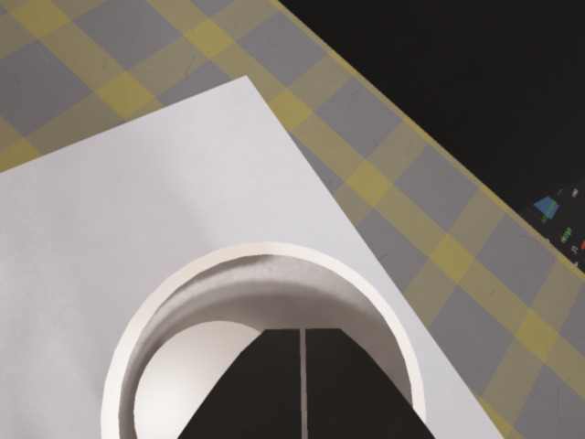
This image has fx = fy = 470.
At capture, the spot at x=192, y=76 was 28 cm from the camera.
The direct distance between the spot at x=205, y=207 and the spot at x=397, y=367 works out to 15 cm.
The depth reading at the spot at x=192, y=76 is 28 cm.
